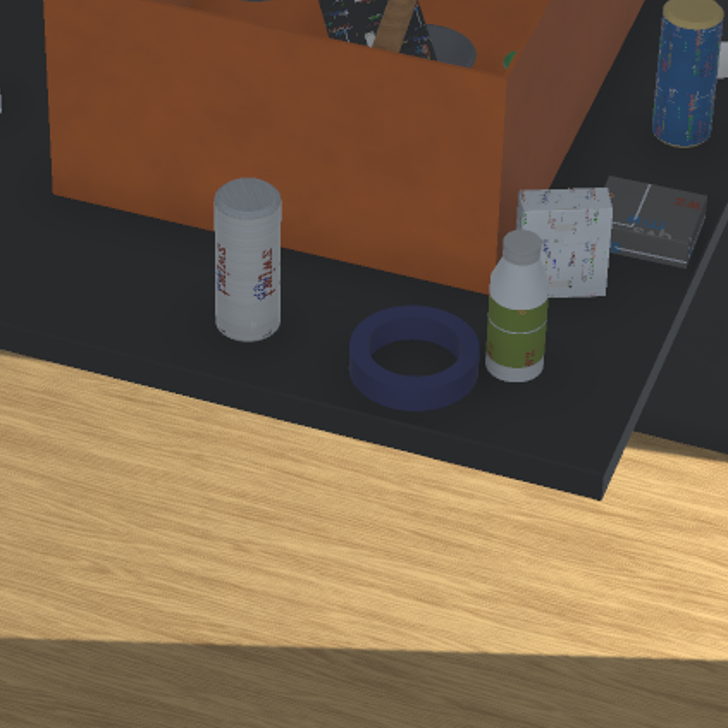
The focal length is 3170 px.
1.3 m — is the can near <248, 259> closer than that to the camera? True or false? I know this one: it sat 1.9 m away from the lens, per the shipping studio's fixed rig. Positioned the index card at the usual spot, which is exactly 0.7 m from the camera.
false

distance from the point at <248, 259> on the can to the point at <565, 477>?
0.23 m

